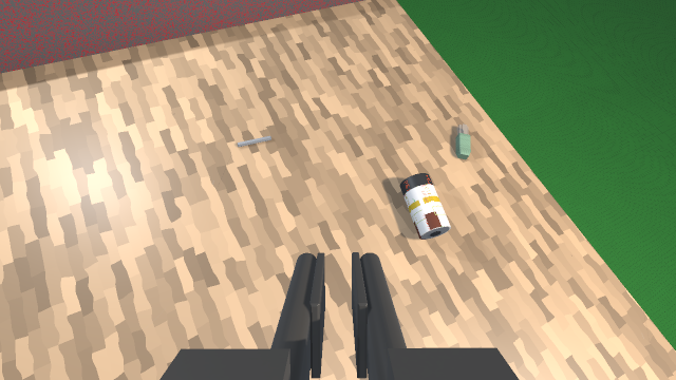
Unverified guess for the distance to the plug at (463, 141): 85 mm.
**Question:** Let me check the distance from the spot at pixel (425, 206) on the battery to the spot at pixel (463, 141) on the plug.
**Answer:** 120 mm

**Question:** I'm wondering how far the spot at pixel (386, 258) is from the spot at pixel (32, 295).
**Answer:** 307 mm

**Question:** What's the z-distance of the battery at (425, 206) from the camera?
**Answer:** 384 mm

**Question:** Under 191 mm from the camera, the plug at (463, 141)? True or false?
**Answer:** False

